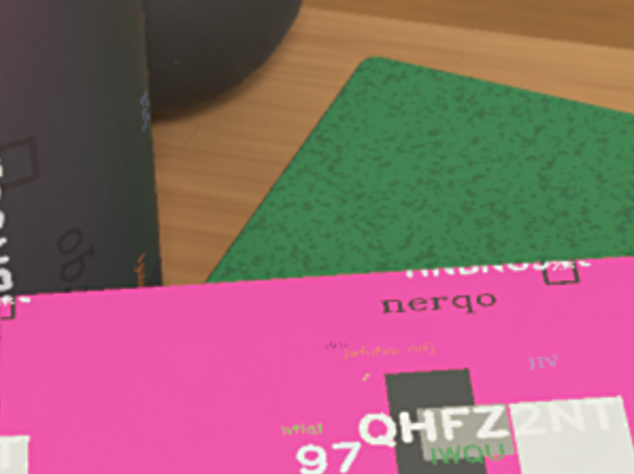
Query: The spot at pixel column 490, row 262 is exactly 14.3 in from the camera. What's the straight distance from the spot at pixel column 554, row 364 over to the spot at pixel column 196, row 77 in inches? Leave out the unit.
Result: 5
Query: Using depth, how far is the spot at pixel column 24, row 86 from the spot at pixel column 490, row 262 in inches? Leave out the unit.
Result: 3.2
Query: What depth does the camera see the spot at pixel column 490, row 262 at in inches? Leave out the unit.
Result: 14.3
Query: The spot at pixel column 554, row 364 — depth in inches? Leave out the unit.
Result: 11.4
